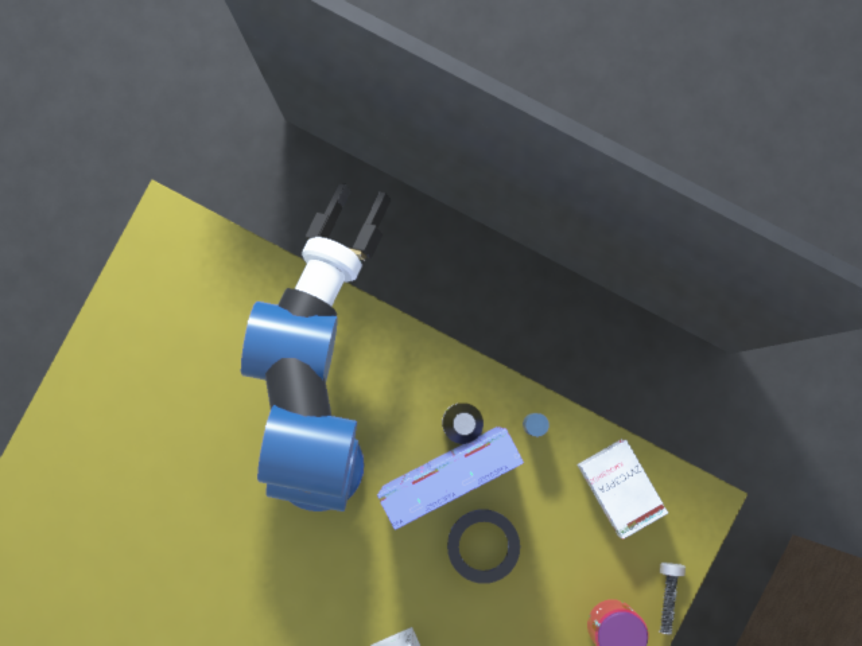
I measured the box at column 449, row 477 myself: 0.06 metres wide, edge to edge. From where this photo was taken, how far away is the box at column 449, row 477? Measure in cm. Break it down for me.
Actual size ~ 6.0 cm (as stated)
Edges: (439, 458), (459, 496)
Size in the image = sqrt((459 - 439)**2 + (496 - 458)**2) = 43 px
Focal length ~ 1530 px
Distance = focal length * actual size / size in the image = 1530 * 6.0 / 43 = 213.5 cm
